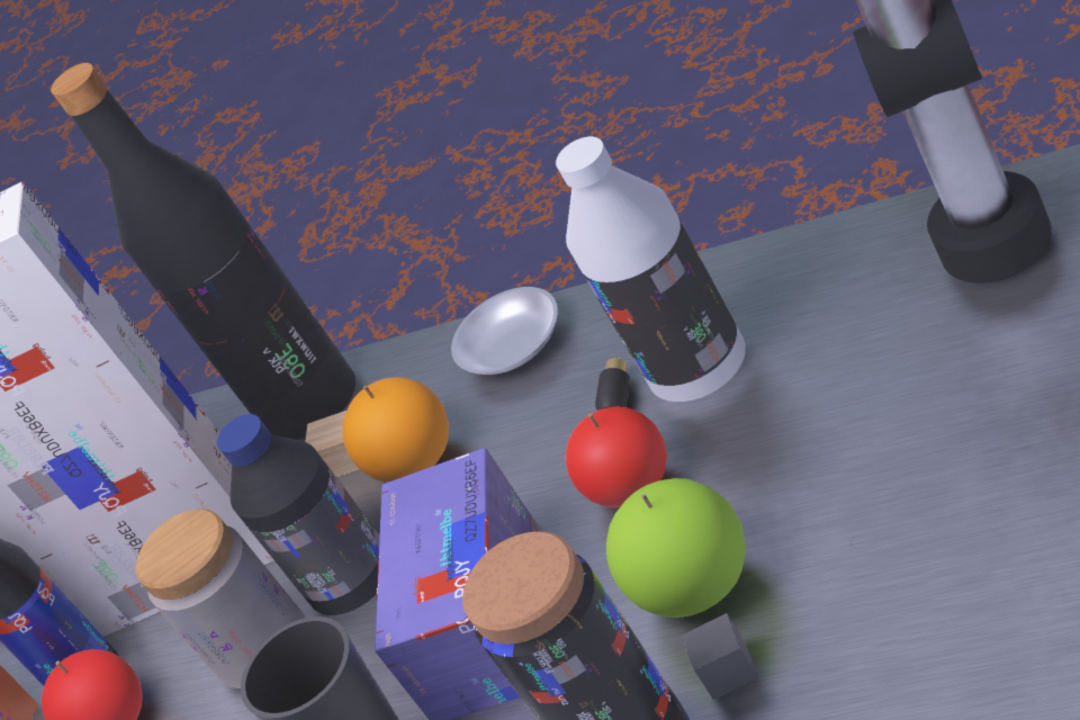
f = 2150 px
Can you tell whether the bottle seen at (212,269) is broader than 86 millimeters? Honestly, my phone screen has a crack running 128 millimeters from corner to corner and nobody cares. Nope
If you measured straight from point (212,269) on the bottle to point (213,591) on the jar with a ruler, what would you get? The distance from point (212,269) on the bottle to point (213,591) on the jar is 230 millimeters.
